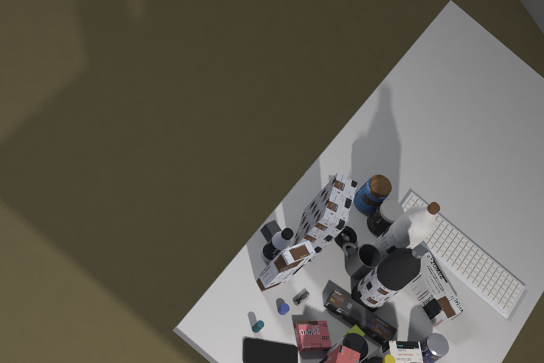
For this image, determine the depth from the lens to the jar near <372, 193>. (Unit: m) The camera is separated from the jar near <372, 193> by 3.37 m.
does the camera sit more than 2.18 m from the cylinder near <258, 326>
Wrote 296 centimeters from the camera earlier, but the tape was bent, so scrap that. Yes.
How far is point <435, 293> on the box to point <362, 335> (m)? A straight line from point <435, 293> on the box to point <362, 335> would be 0.26 m long.
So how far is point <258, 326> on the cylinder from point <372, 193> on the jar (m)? The distance from point <258, 326> on the cylinder to point <372, 193> on the jar is 0.54 m.
